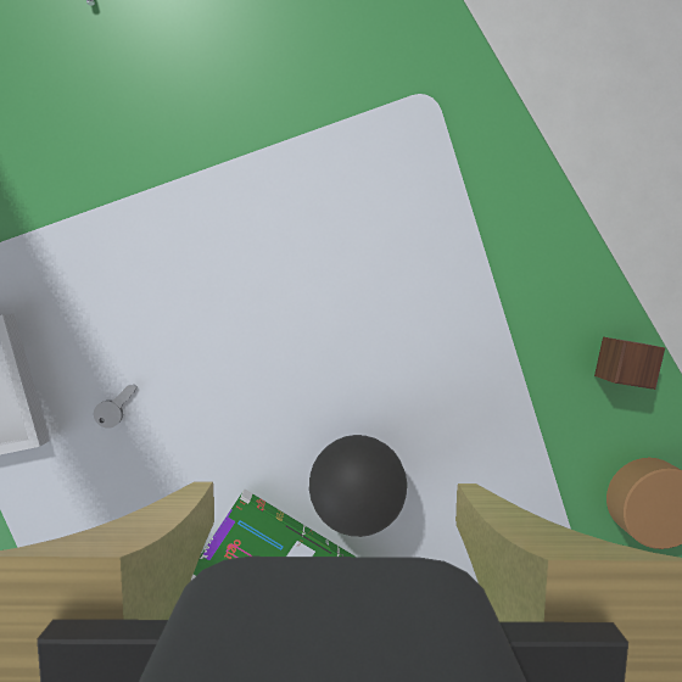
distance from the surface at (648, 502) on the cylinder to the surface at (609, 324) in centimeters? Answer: 13
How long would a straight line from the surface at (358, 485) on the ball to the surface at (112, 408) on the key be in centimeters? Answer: 18.7
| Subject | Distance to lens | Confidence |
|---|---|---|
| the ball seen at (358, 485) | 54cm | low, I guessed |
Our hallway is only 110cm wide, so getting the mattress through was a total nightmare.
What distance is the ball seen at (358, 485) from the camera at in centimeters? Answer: 31.7
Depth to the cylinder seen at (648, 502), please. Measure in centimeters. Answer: 36.6
